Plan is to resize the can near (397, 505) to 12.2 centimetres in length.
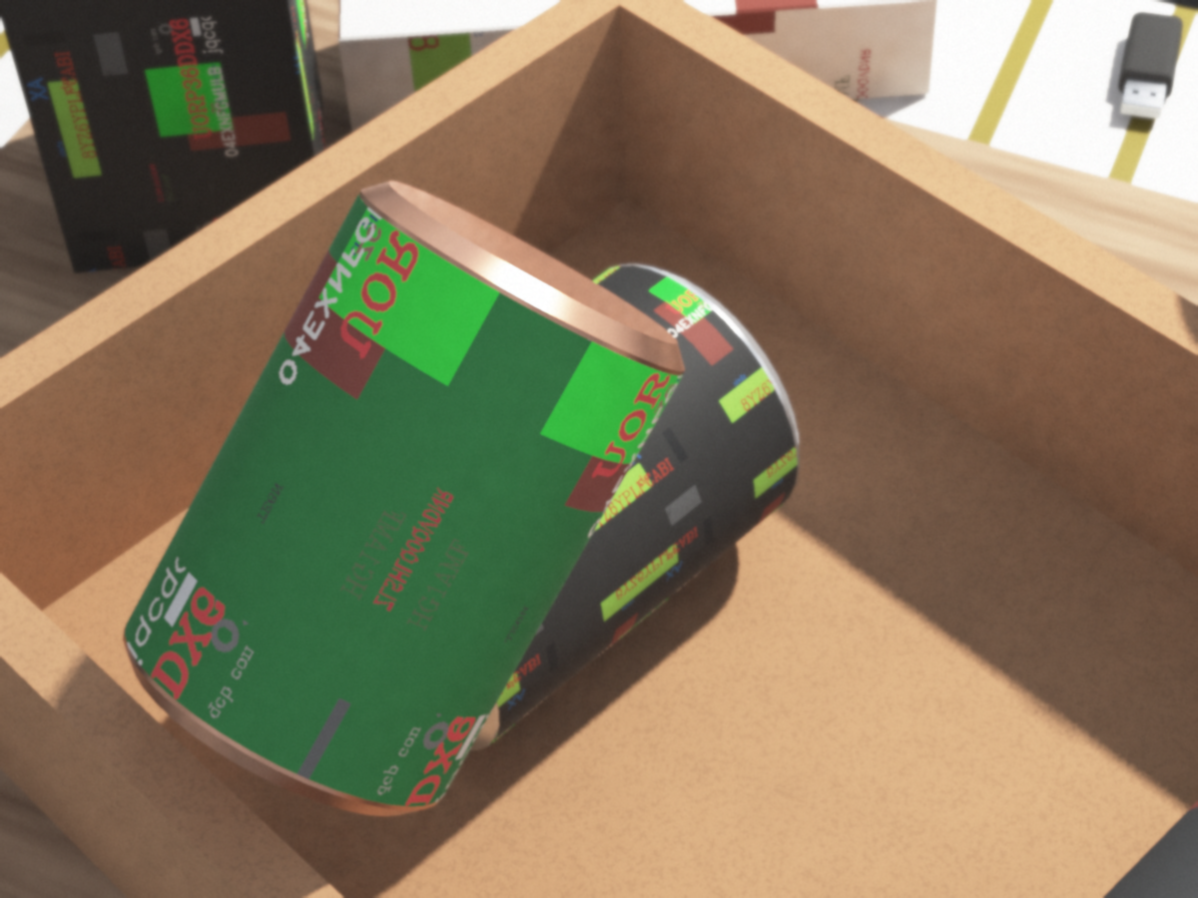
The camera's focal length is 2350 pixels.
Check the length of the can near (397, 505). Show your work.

Depth ≈ 46.6 cm
Edges: (250, 770), (539, 250)
Apparent size = √((539 − 250)² + (770 − 250)²) = 595 px
True size = depth × apparent size / focal length = 46.6 × 595 / 2350 = 11.8 cm
